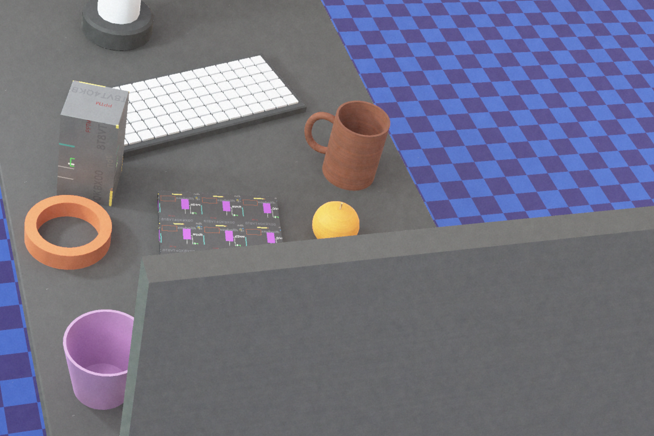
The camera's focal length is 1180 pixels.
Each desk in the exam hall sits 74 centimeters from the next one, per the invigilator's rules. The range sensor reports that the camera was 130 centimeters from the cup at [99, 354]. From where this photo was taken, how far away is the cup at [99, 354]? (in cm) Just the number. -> 130
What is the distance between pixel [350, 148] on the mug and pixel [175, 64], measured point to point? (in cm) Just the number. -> 33
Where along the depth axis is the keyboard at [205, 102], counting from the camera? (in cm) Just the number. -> 164
